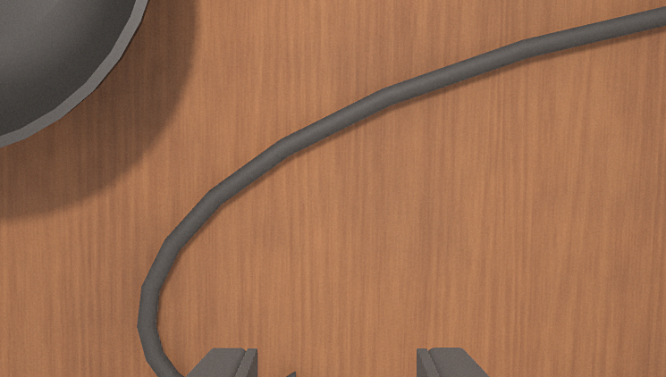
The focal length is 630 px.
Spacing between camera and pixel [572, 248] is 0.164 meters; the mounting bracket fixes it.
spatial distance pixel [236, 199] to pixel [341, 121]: 0.034 meters
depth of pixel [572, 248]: 0.164 meters
